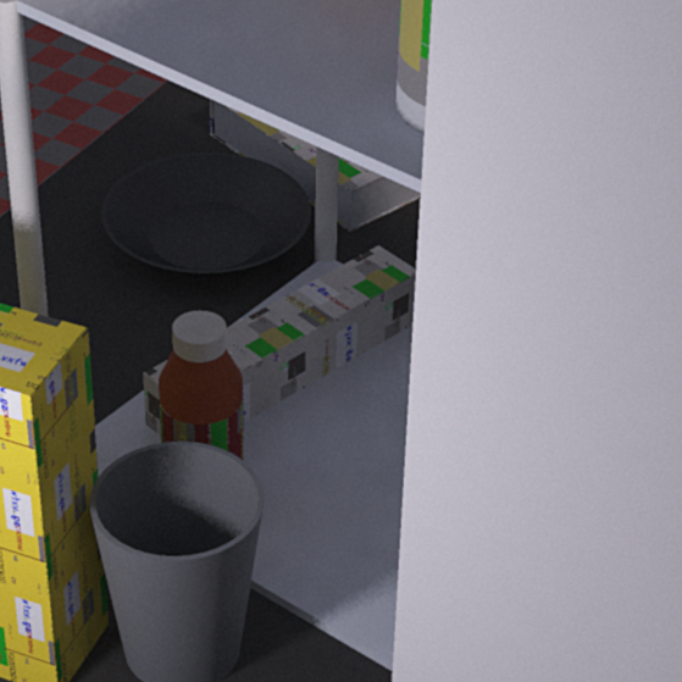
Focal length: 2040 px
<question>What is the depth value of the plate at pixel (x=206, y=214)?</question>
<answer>144.7 cm</answer>
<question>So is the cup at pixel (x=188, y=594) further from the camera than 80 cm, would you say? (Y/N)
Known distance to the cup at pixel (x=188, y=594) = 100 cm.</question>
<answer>Y</answer>
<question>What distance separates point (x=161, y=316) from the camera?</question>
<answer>130.5 cm</answer>
